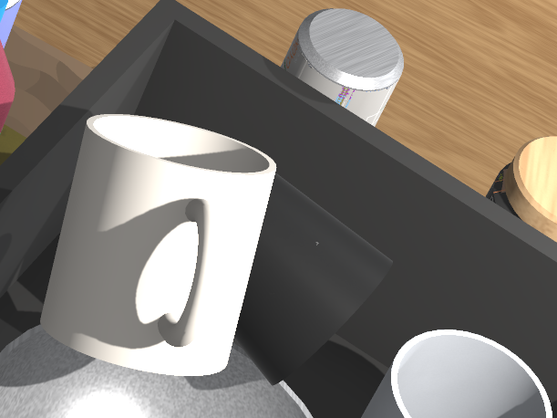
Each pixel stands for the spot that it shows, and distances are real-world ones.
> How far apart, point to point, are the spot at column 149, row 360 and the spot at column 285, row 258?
0.09 metres
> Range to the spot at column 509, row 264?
1.39 metres
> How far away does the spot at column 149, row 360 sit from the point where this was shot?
1.24 metres
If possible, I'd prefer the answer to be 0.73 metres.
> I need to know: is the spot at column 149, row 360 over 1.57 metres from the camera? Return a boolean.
False
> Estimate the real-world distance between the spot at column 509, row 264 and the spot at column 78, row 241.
0.24 metres
